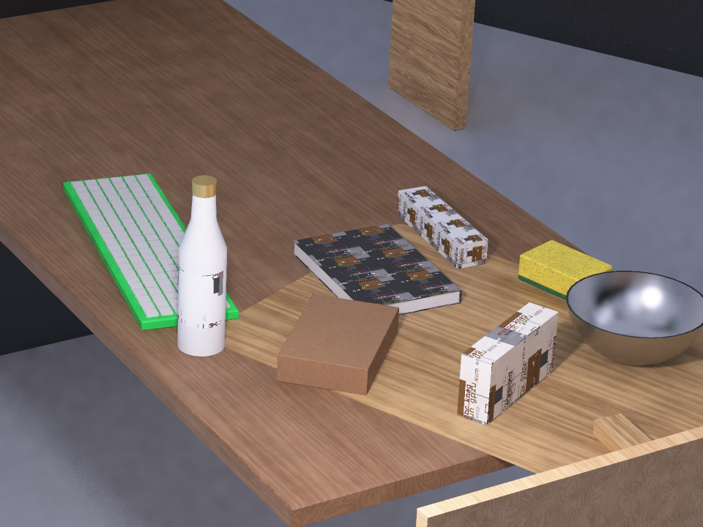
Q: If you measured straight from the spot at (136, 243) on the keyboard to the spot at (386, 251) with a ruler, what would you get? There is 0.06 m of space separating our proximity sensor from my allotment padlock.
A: 0.34 m
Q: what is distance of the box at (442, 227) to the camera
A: 3.42 m
